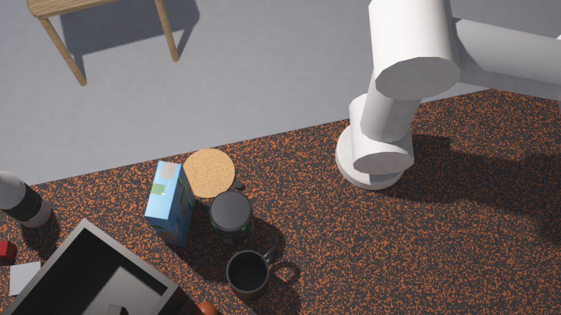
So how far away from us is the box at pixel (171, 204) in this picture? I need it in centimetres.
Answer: The camera is separated from the box at pixel (171, 204) by 84.2 cm.
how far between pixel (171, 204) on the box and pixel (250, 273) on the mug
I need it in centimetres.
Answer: As the crow flies, pixel (171, 204) on the box to pixel (250, 273) on the mug is 22.7 cm.
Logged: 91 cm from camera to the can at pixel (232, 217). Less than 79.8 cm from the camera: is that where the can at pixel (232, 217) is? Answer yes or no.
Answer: no
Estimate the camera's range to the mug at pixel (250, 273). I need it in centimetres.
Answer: The mug at pixel (250, 273) is at a depth of 97.9 cm.
